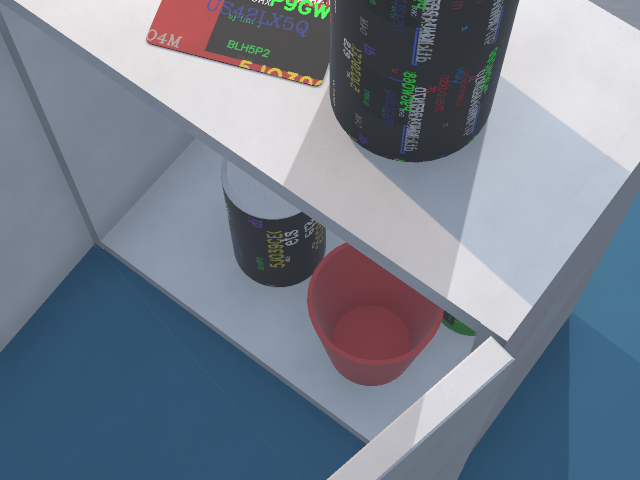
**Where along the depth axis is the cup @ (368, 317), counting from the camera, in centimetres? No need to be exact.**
about 81 cm

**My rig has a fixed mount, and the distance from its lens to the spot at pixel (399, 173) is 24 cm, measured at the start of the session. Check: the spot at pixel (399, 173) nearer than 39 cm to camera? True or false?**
true

